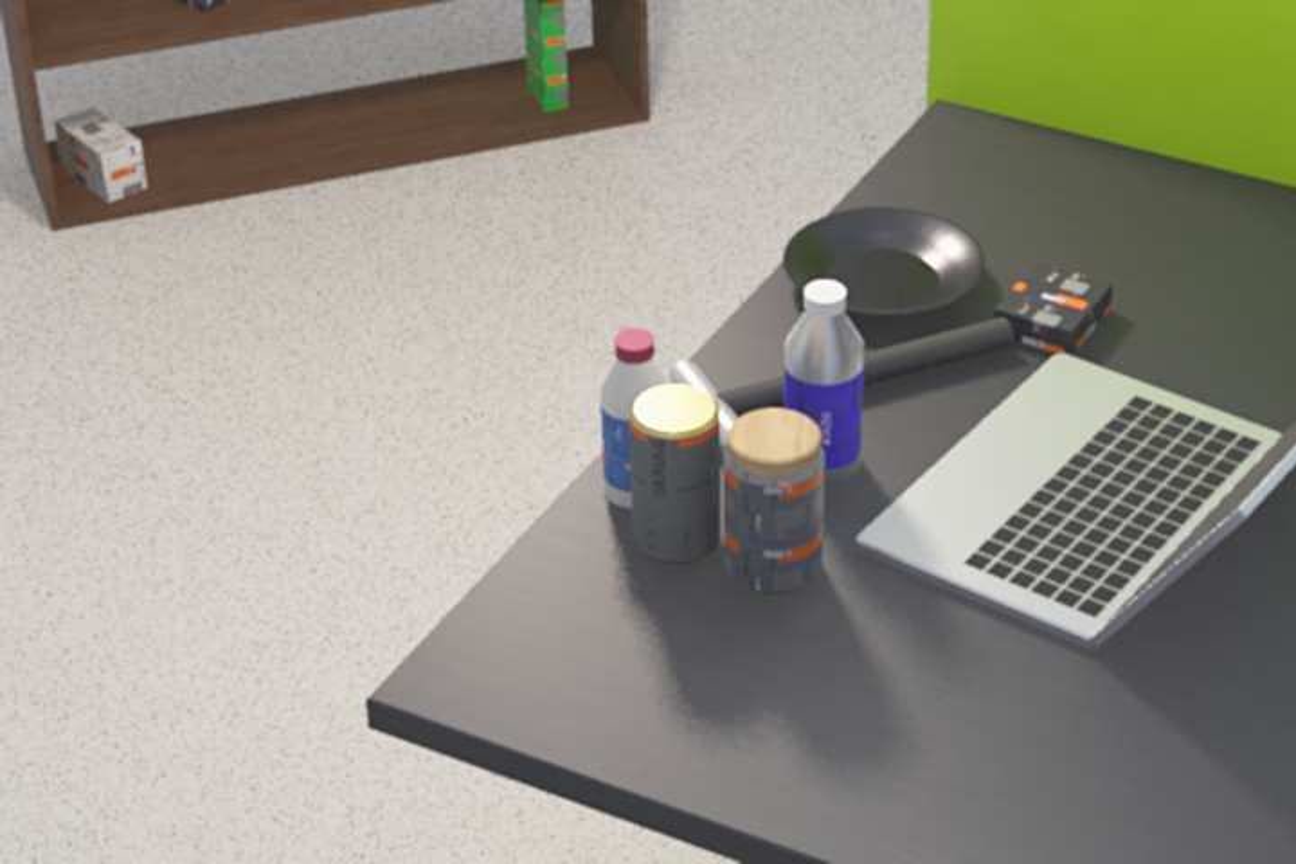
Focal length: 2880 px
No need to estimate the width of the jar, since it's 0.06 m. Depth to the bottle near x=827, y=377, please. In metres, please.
approx. 1.82 m
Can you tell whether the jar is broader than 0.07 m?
nope
